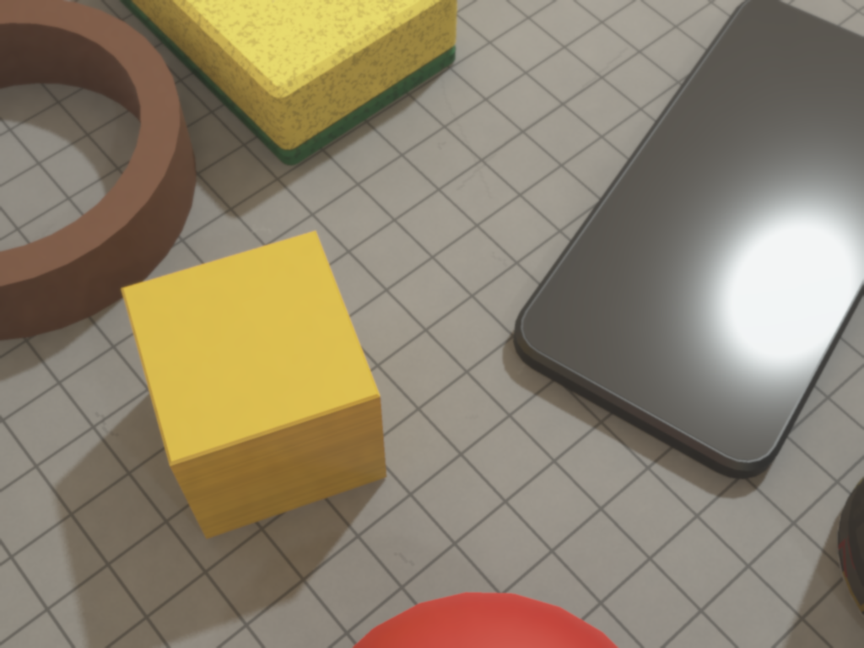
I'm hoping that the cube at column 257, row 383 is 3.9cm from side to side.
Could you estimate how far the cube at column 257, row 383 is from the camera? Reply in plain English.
I'd estimate 22.8cm.
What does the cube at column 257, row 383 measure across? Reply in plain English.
My estimate is 4.3cm.
